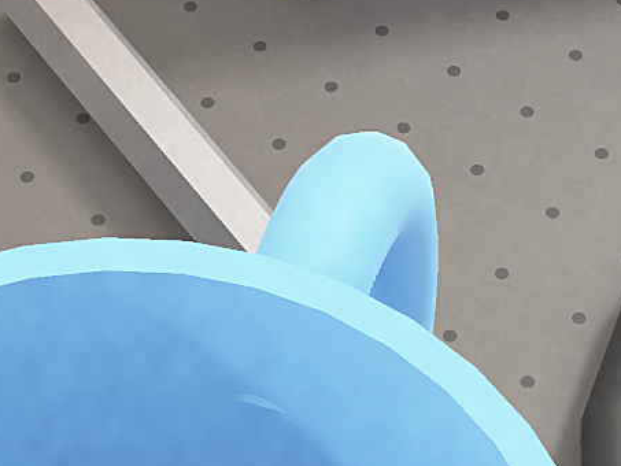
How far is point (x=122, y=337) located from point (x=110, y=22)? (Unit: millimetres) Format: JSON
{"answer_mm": 132}
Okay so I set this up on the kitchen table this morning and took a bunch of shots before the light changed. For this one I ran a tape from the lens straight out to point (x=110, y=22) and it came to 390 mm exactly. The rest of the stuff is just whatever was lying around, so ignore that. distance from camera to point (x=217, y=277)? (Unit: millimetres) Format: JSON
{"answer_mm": 253}
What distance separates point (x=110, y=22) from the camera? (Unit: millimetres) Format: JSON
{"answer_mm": 390}
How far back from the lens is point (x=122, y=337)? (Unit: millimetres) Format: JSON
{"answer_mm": 261}
